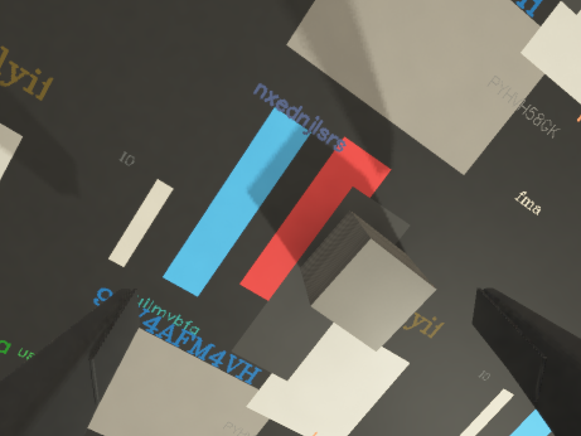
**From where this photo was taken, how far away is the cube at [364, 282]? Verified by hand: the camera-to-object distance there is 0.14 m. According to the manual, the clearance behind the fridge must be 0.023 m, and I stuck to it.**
0.14 m from the camera.

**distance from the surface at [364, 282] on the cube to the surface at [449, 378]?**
It comes to 0.078 m.

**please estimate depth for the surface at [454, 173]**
0.161 m.

